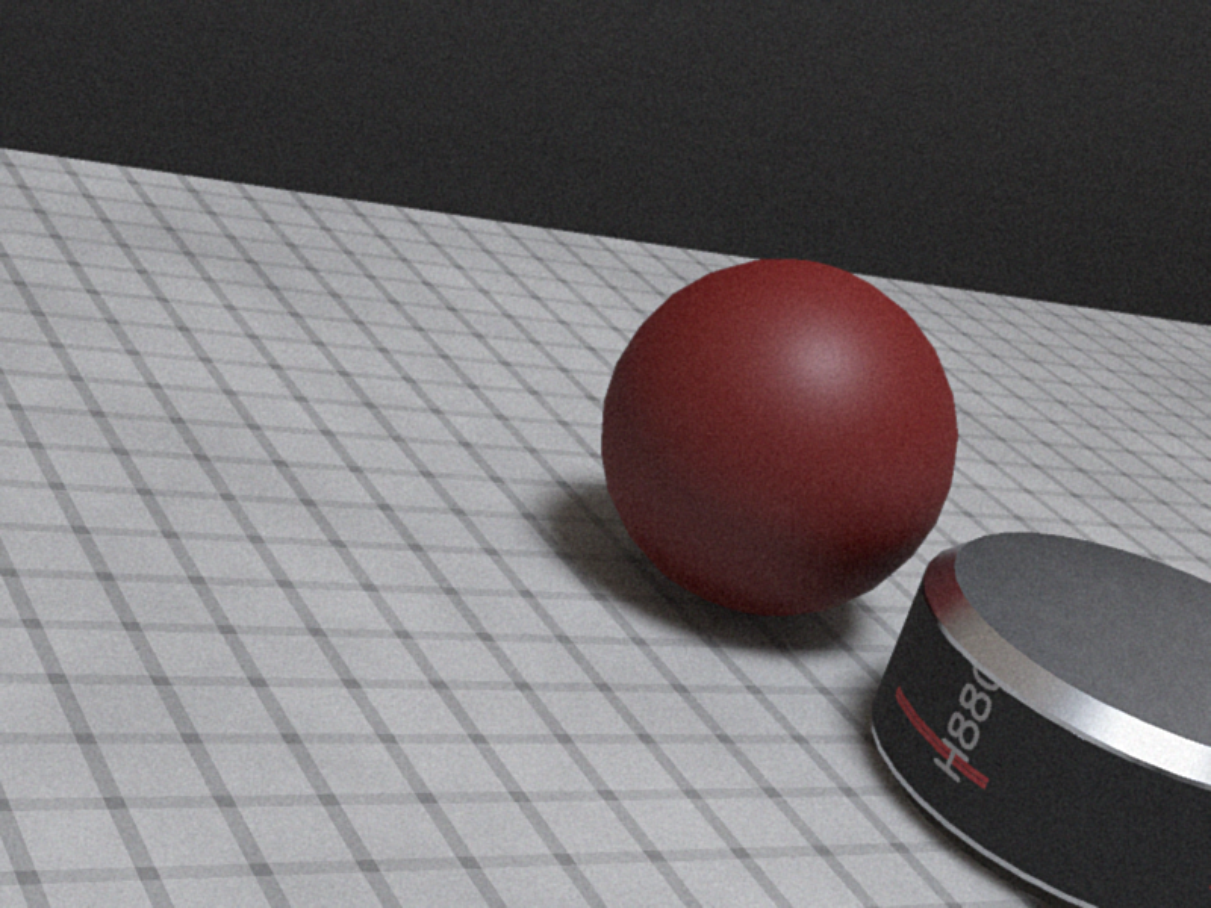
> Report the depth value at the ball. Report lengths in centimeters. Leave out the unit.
36.9
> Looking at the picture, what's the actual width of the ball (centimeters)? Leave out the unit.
6.5
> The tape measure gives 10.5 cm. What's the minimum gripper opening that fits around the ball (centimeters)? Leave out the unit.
10.5
